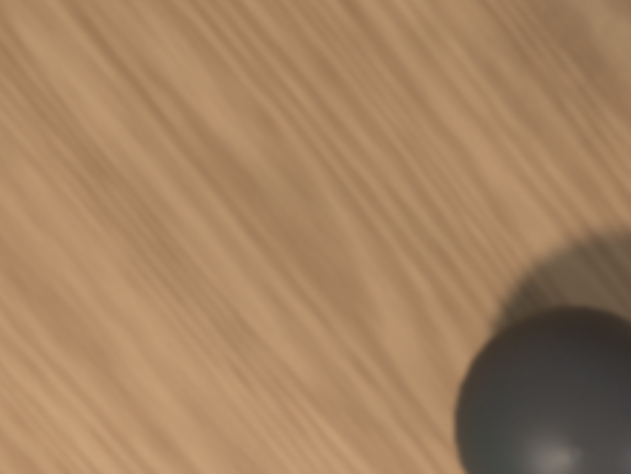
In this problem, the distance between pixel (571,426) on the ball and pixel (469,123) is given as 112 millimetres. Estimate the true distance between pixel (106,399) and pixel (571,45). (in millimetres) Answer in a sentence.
It comes to 193 millimeters.
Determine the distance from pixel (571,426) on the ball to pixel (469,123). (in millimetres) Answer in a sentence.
It comes to 112 millimeters.
